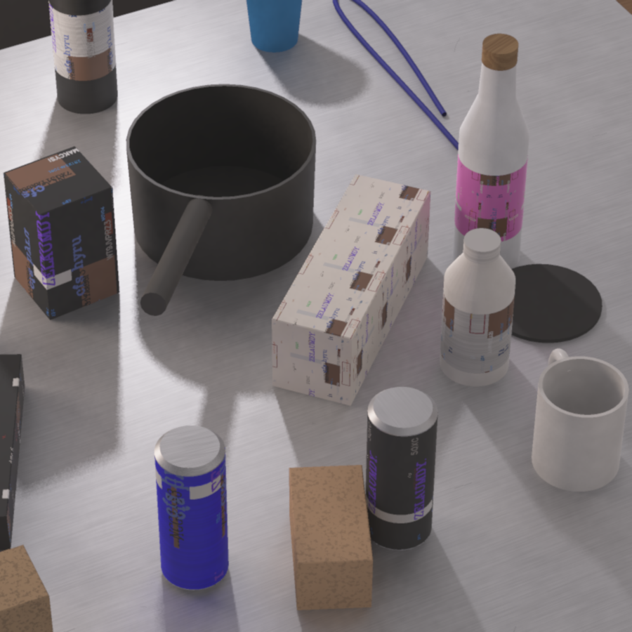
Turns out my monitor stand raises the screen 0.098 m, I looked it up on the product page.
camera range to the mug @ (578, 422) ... 1.8 m
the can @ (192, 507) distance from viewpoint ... 1.8 m
